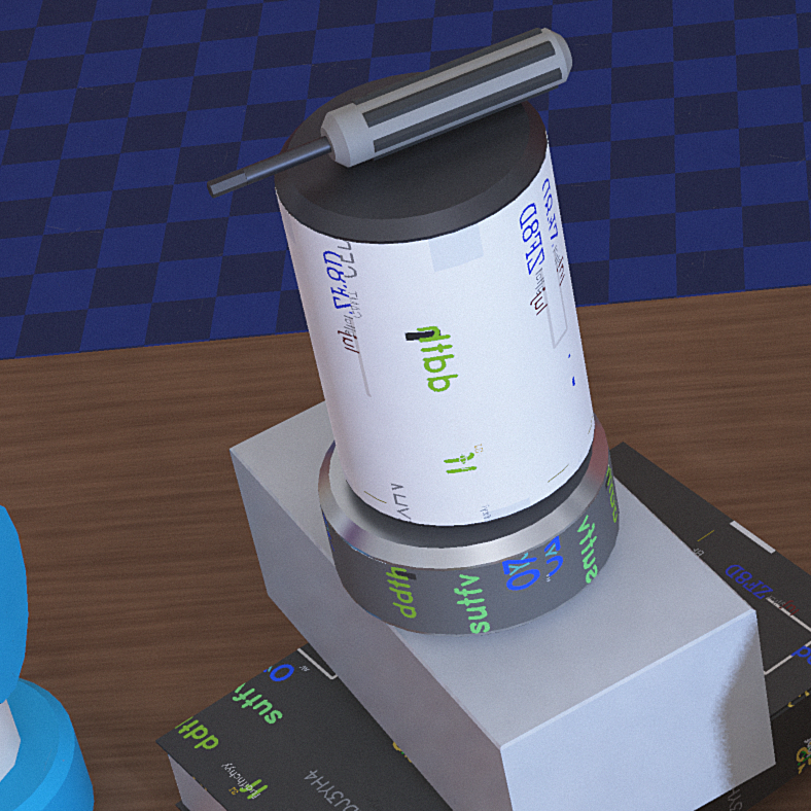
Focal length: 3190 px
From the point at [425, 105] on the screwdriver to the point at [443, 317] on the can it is 0.06 m.
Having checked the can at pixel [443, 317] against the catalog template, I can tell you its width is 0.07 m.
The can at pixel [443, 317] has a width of 0.07 m.
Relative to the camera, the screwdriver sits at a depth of 0.81 m.
